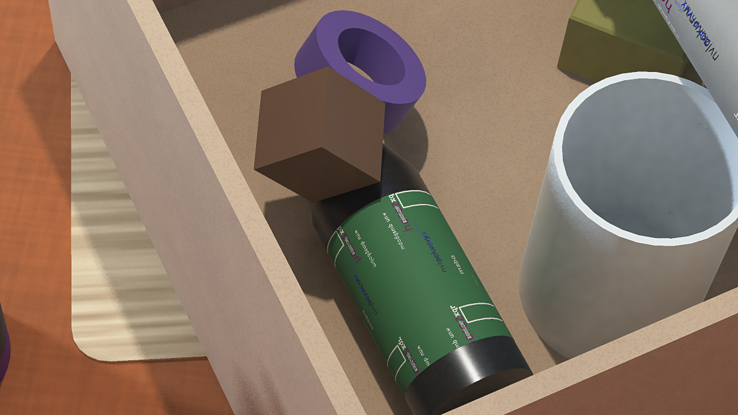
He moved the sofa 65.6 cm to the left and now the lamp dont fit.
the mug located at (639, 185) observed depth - 74.4 cm
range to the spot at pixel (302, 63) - 74 cm
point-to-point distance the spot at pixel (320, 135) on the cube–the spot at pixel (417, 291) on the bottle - 7.1 cm
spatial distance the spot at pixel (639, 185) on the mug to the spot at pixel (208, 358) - 18.9 cm
